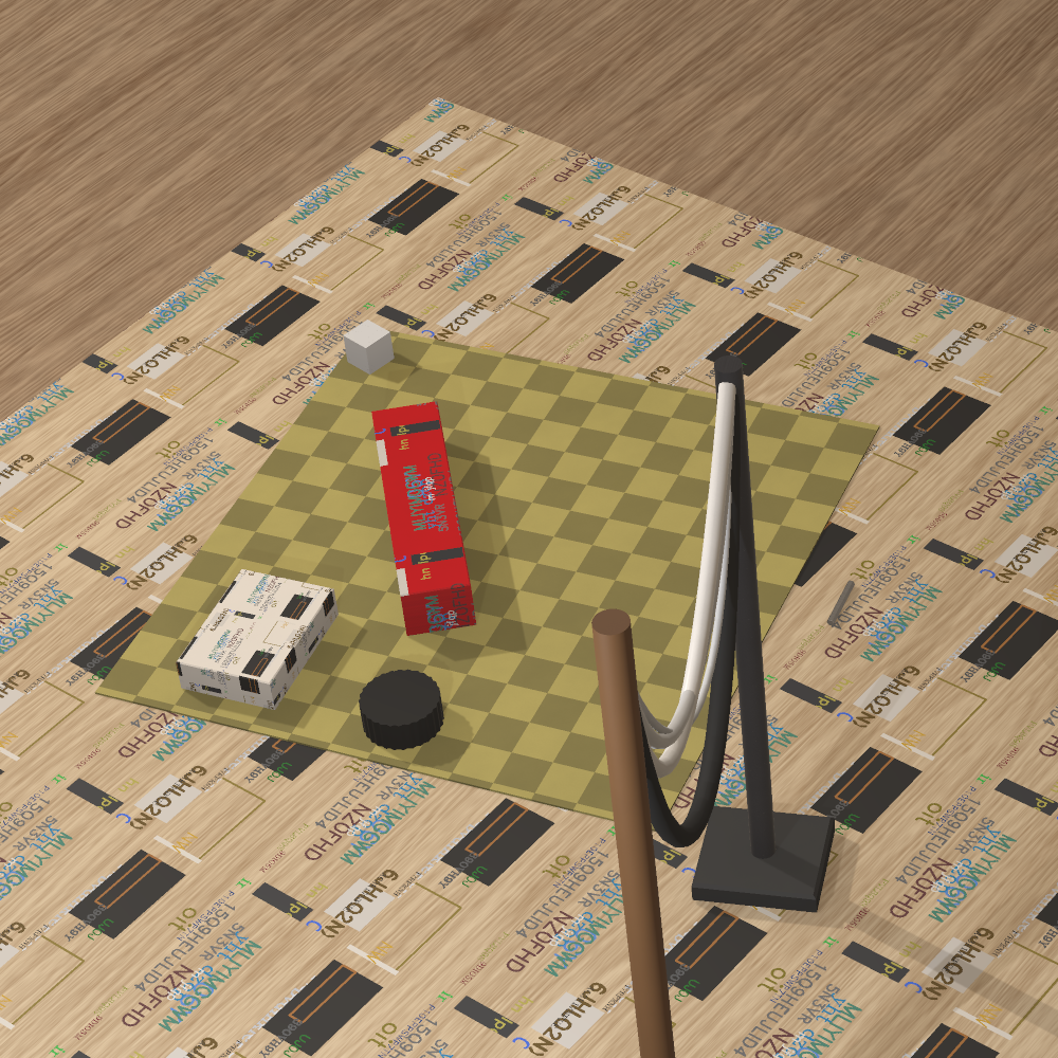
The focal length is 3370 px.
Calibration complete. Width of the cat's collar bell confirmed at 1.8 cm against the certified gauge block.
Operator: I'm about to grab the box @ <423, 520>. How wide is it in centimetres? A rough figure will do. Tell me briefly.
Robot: 5 cm
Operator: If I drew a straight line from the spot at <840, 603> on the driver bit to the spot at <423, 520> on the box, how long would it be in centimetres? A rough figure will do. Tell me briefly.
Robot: The distance is about 28 cm.
